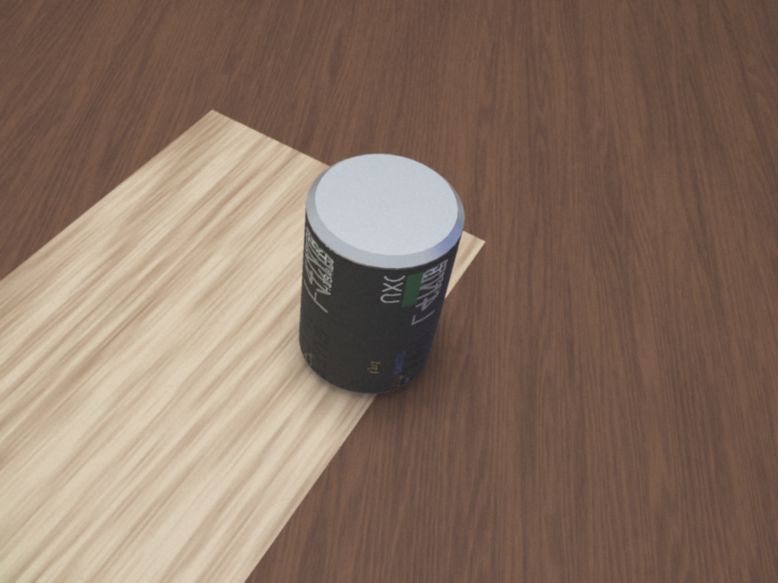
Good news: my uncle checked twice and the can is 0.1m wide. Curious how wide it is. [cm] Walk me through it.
True span = 10.0 cm (as stated)
No estimate is needed, so the answer is 10.0 cm.
